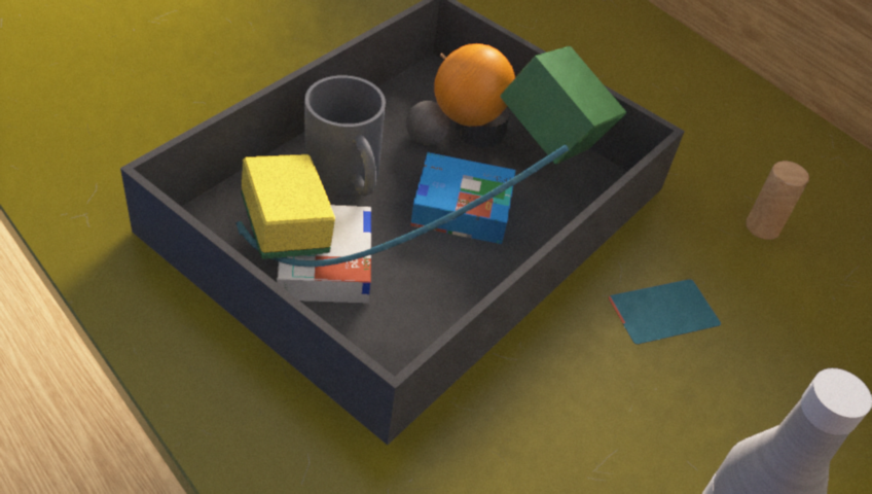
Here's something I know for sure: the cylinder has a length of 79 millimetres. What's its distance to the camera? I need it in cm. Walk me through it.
Physical size ≈ 7.9 cm, as given
Opposite edges: (758, 235), (796, 163)
Size in the image = √((796 − 758)² + (235 − 163)²) = 81 px
Focal length ≈ 940 px
Distance = focal length × physical size ÷ size in the image = 940 × 7.9 ÷ 81 = 91.7 cm
